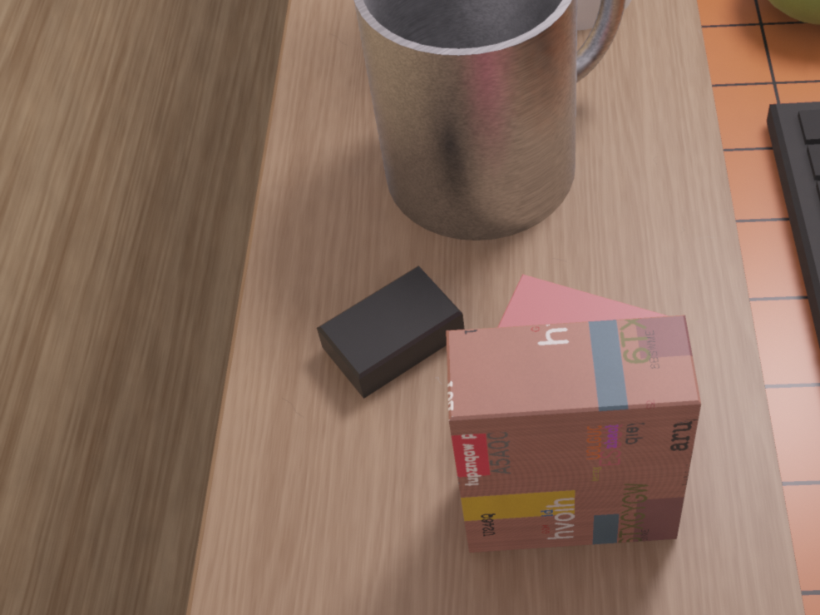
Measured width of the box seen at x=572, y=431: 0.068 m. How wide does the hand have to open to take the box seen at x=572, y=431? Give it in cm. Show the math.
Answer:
Actual span ≈ 6.8 cm (given)
No estimate is needed, so the answer is 6.8 cm.
